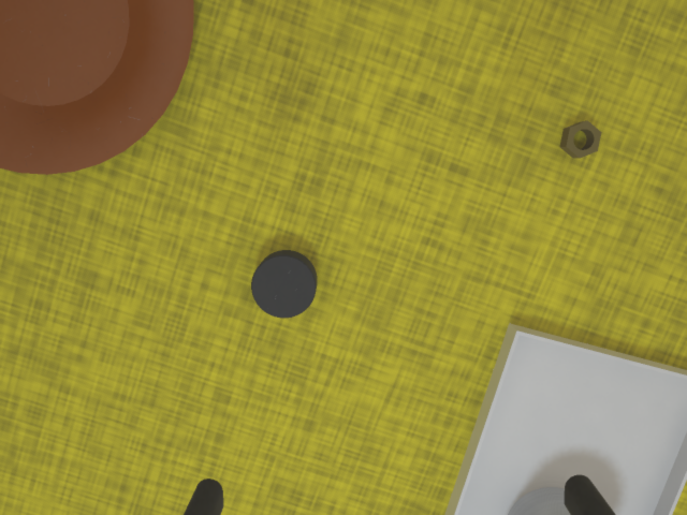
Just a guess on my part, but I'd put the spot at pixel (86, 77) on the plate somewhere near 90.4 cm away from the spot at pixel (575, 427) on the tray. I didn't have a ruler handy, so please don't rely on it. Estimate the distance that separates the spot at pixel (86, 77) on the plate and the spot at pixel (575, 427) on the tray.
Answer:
Measured in 3D, the distance from the spot at pixel (86, 77) on the plate to the spot at pixel (575, 427) on the tray is 38 cm.
